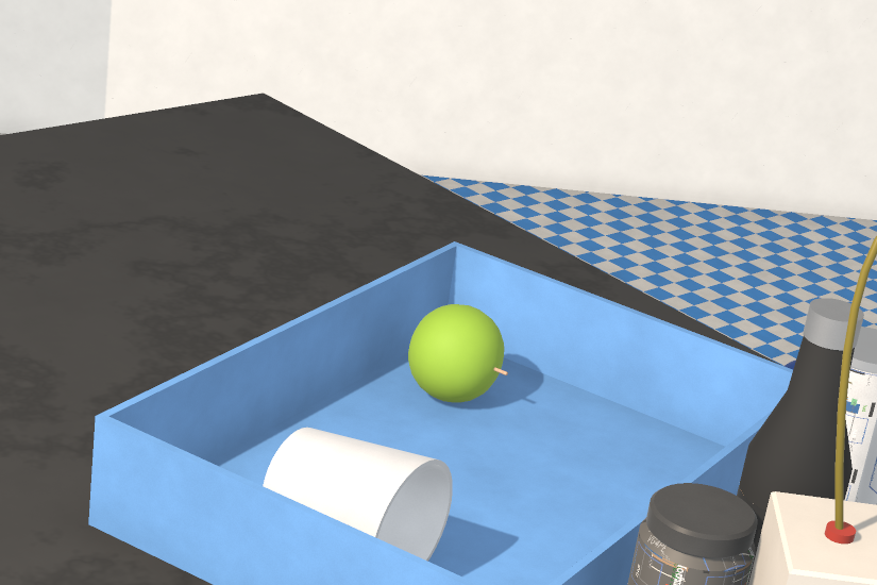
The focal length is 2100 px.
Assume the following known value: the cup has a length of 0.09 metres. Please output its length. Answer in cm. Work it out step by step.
Real size = 9.0 cm (as stated)
No estimate is needed, so the answer is 9.0 cm.
